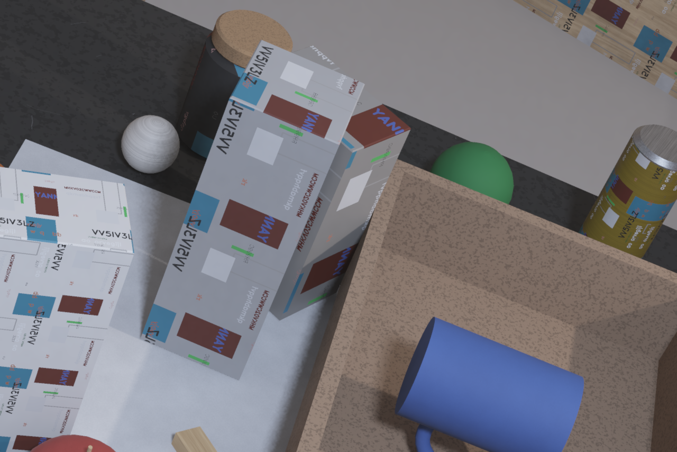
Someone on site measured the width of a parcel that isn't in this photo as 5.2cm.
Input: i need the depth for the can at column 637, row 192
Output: Somewhere near 136.3cm.
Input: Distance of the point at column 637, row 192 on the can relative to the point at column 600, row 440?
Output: Around 19.6cm.
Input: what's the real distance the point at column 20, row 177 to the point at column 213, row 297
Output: Approximately 21.9cm.
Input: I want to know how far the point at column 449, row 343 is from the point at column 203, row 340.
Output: roughly 16.8cm
